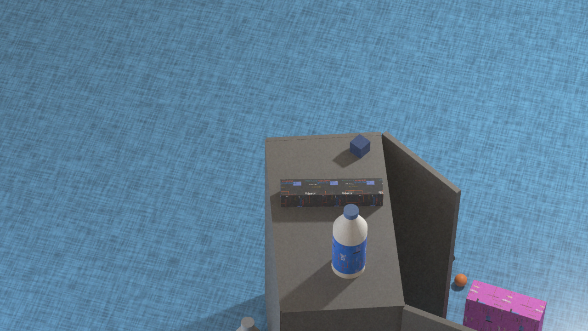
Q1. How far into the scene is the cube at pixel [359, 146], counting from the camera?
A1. approx. 4.28 m

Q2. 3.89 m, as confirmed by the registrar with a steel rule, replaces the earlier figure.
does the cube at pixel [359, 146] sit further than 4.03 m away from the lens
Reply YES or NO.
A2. NO

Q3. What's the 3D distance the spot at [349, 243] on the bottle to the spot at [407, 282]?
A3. approx. 0.59 m

